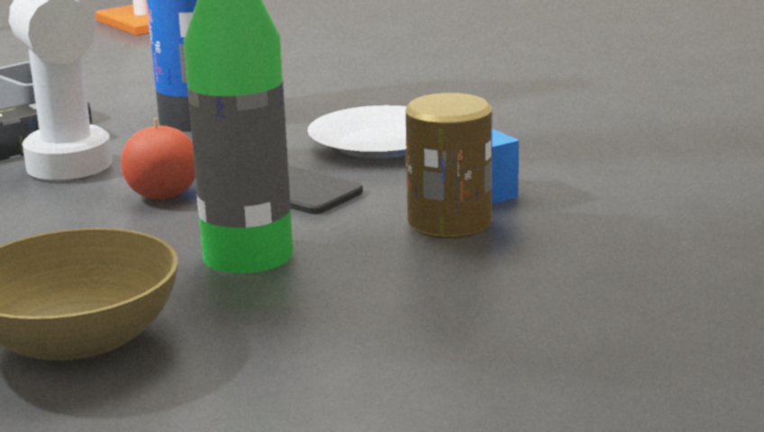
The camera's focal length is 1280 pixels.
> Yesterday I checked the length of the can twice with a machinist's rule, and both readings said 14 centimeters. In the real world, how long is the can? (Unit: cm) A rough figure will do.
The span of the can along its longest direction is 14 centimeters.
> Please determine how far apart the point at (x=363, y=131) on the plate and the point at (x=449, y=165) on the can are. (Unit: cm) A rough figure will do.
As the crow flies, the point at (x=363, y=131) on the plate to the point at (x=449, y=165) on the can is 34 centimeters.
